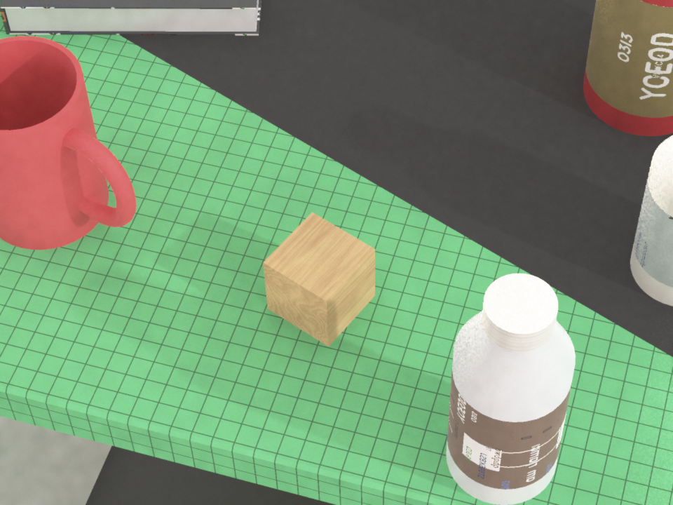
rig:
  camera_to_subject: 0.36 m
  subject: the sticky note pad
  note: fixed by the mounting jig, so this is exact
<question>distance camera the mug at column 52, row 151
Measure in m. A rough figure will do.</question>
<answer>0.74</answer>
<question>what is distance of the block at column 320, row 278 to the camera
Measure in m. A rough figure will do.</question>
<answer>0.73</answer>
